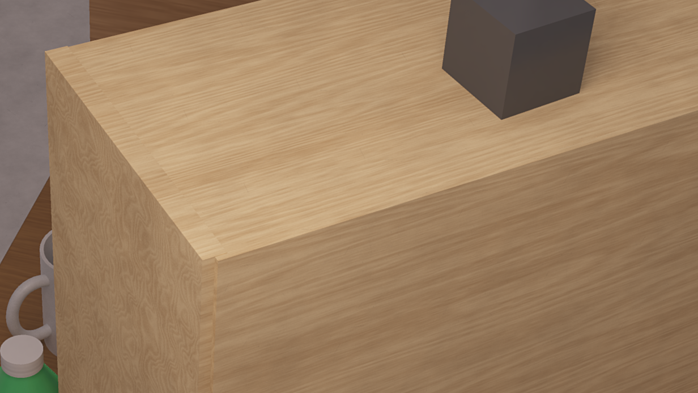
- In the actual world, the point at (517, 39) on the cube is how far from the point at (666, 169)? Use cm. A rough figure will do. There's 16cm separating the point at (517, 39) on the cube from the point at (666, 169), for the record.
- 16cm.
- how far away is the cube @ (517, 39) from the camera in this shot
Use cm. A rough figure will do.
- 105cm.
